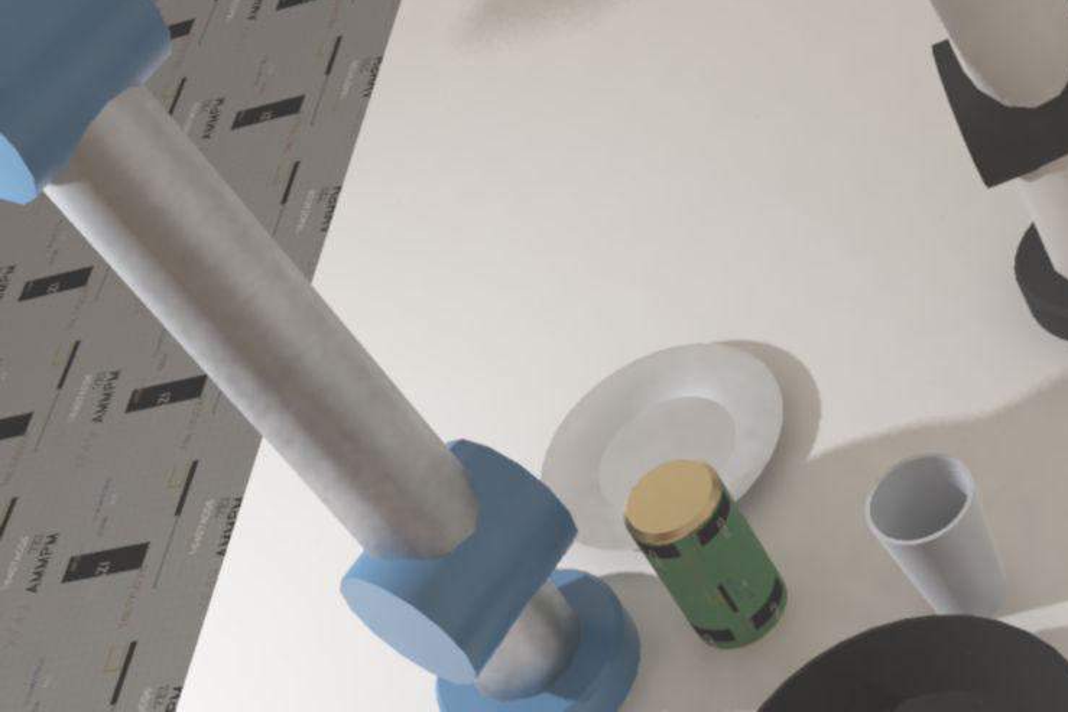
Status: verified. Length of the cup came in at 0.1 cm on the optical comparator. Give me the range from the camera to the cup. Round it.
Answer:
1.5 m.
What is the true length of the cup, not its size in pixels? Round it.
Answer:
That 0.1 cm doesn't fit this picture. I'd estimate 0.1 m.
